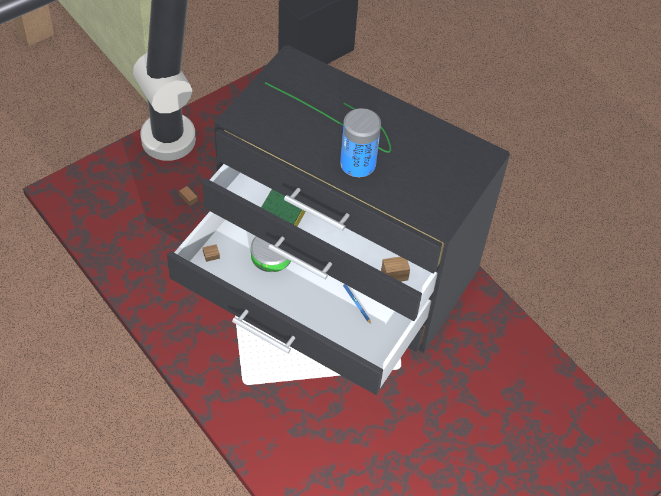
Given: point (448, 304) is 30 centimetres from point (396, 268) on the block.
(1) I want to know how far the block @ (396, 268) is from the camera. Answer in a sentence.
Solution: The range from the camera to the block @ (396, 268) is 296 centimetres.
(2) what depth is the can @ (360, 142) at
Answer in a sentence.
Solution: The distance from the camera to the can @ (360, 142) is 275 centimetres.
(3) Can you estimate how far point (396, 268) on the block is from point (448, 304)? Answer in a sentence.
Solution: Going straight from point (396, 268) on the block to point (448, 304) covers 30 centimetres.
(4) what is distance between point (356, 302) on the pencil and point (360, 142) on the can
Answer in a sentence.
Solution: Point (356, 302) on the pencil and point (360, 142) on the can are 54 centimetres apart.
